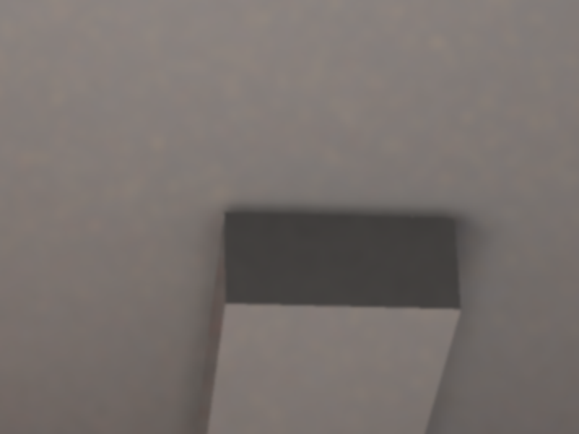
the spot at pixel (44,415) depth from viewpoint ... 70.4 centimeters.
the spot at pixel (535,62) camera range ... 57.1 centimeters.
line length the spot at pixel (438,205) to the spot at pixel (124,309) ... 8.9 centimeters.
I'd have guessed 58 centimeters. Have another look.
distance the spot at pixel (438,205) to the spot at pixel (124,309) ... 8.9 centimeters.
